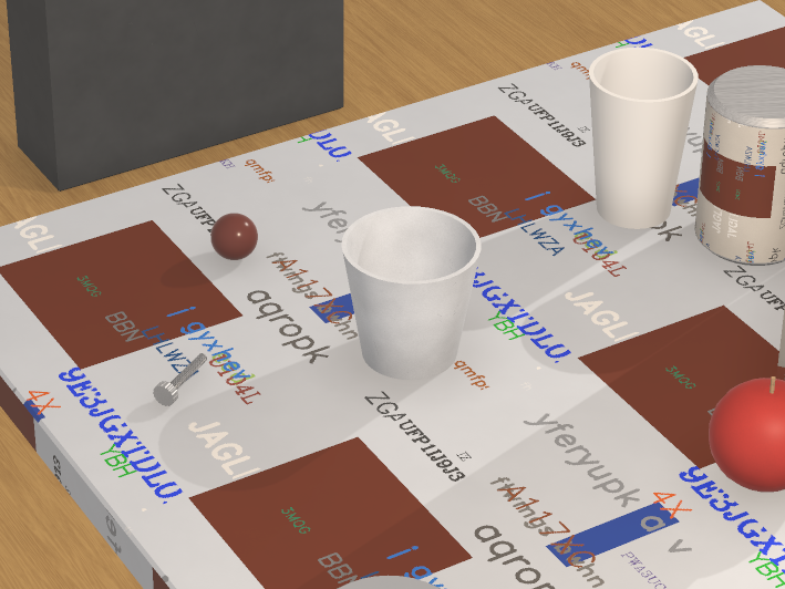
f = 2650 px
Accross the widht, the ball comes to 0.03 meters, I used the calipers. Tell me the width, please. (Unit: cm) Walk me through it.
True span ≈ 3.0 cm (as stated)
So the width is 3.0 cm.
